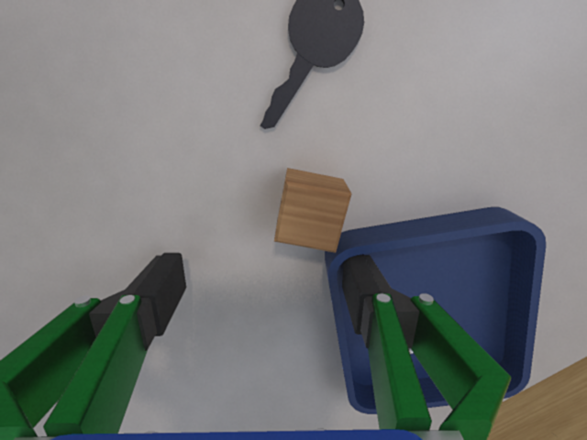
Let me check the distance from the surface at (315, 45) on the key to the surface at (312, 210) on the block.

about 6.3 cm

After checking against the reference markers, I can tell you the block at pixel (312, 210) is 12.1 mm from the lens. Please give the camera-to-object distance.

I think there's been a mix-up: it looks like 12.1 cm, not 12.1 mm.

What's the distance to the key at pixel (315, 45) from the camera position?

about 12 cm

